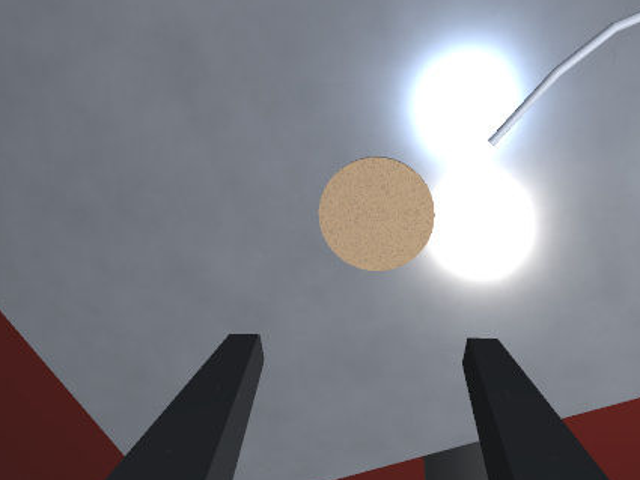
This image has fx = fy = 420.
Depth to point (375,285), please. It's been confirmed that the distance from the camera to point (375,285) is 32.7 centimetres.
The camera is 32.7 centimetres from point (375,285).
